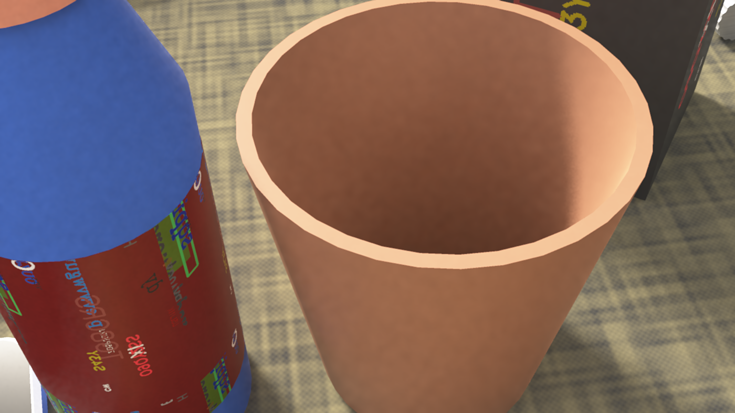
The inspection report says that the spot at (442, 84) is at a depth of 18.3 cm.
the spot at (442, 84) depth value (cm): 18.3
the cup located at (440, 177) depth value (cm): 19.8
